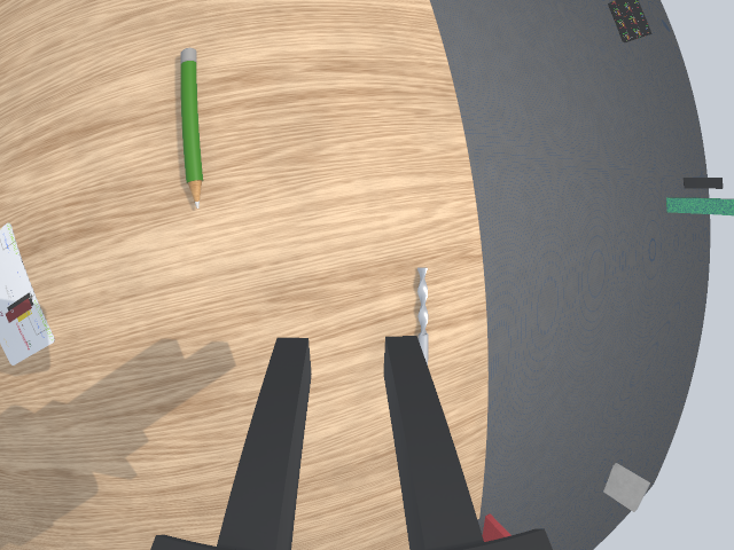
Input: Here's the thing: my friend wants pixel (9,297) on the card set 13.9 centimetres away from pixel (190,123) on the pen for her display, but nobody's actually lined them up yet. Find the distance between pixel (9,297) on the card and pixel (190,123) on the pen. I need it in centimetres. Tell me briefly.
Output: Just about 17.1 centimetres.
